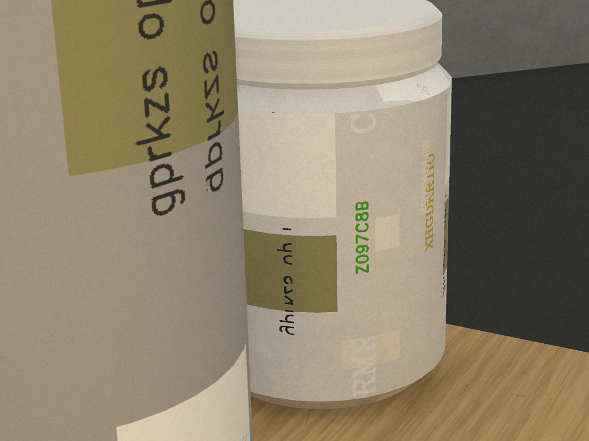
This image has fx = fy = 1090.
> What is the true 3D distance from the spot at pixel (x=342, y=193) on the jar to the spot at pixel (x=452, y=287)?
2021 millimeters
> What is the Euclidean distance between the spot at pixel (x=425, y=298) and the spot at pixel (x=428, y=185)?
33 millimeters
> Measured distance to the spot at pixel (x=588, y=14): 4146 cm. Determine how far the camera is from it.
That 4146 cm doesn't fit this picture. I'd estimate 4146 millimeters.
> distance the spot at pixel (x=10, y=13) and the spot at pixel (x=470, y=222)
2511 millimeters
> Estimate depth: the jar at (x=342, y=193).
282 millimeters
